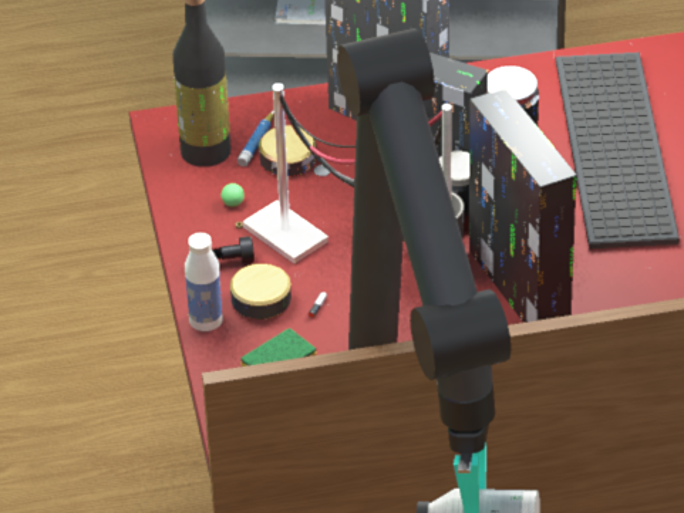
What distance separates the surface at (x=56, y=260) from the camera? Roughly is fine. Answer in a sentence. The surface at (x=56, y=260) has a depth from the camera of 18 ft.
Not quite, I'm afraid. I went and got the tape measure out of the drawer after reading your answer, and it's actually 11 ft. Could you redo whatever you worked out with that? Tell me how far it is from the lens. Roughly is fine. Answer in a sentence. Along the camera's viewing axis, the surface at (x=56, y=260) is 11 ft out.
